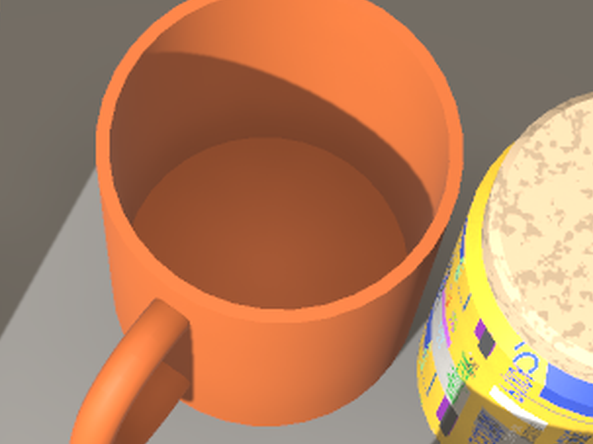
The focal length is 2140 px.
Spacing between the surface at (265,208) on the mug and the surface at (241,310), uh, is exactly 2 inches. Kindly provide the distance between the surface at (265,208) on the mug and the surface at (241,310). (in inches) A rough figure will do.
Straight line: 2 inches.
